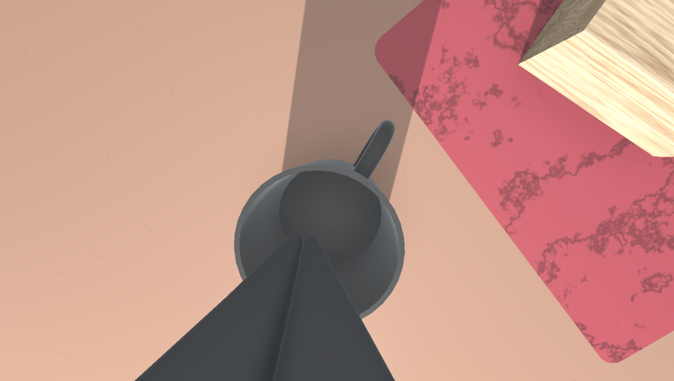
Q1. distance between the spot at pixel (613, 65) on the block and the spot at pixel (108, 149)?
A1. Approx. 14.4 inches

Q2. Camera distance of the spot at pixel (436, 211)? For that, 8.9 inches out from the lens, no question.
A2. 8.9 inches

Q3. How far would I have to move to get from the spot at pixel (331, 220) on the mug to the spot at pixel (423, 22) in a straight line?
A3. Approx. 6.7 inches

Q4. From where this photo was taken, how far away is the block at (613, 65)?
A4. Approx. 6.2 inches

